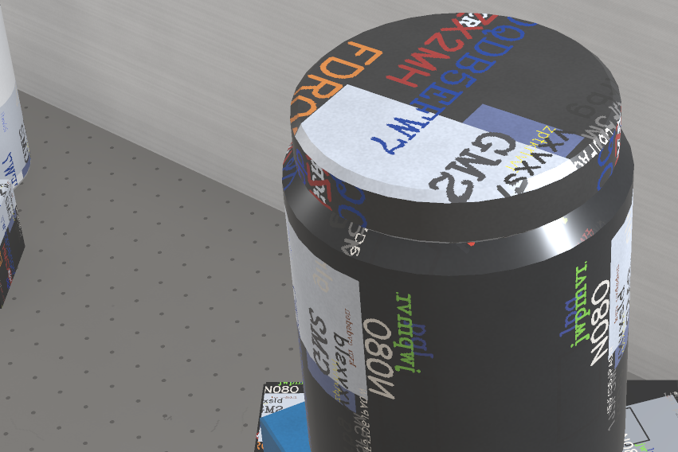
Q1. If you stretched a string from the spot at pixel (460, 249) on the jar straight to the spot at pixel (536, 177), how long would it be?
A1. 24 mm.

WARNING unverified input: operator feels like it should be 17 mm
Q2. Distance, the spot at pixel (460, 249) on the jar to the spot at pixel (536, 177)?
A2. 24 mm.

